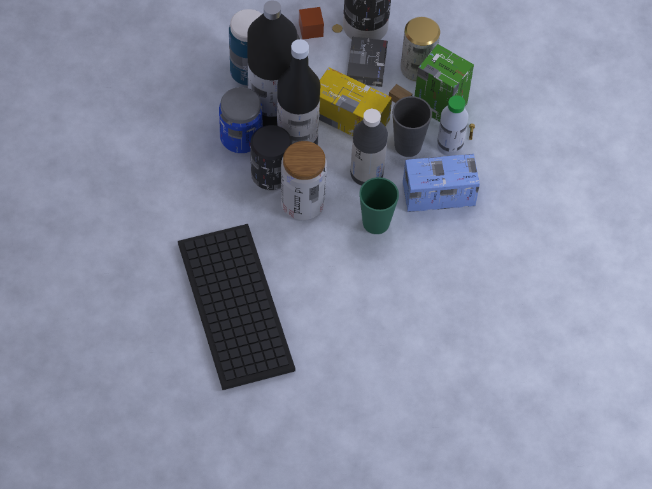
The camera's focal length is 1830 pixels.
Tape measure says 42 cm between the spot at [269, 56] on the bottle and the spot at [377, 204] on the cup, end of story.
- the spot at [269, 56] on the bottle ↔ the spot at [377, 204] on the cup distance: 42 cm
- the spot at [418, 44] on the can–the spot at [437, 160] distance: 29 cm
